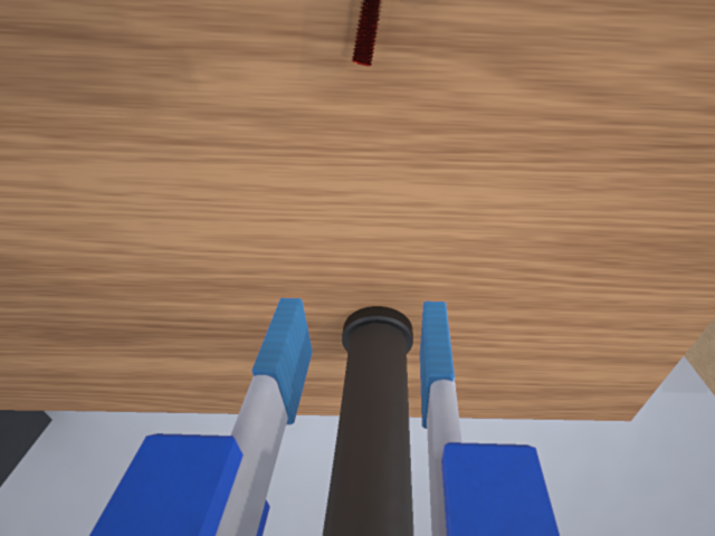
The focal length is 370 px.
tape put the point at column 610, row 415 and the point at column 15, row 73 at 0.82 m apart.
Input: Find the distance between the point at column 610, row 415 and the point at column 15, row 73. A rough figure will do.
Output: 0.82 m
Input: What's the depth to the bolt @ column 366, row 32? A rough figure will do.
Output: 0.26 m
